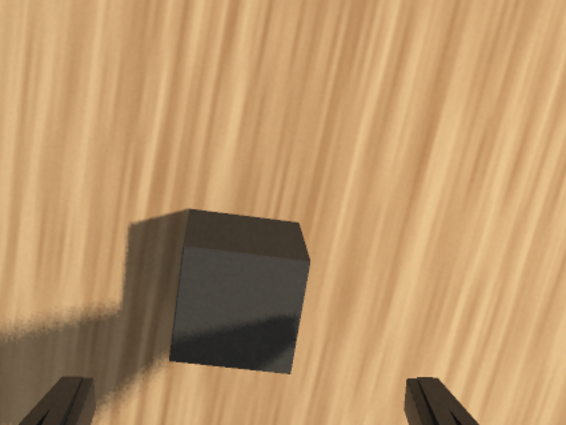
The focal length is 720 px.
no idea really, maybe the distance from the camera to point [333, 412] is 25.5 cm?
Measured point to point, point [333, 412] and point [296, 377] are 1.8 cm apart.
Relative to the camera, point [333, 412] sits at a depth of 23.6 cm.
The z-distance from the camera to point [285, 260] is 18.4 cm.
